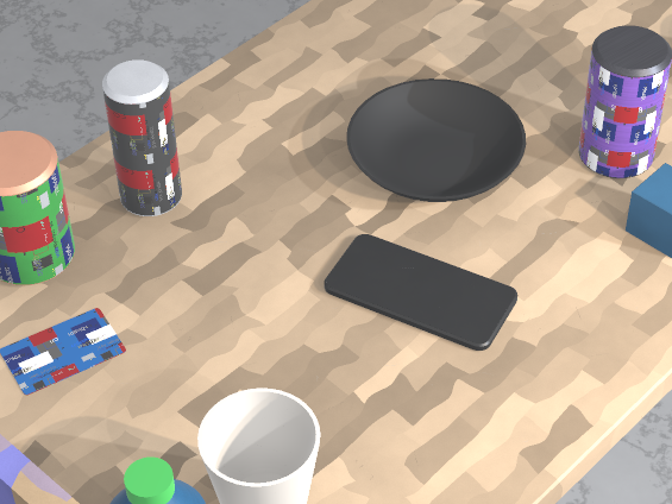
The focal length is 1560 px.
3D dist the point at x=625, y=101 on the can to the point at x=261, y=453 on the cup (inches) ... 16.9
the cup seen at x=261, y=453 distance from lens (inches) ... 44.4
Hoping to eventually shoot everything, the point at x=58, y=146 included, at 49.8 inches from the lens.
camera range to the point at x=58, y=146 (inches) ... 109.2
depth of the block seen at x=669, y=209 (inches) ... 49.6
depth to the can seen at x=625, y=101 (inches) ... 50.7
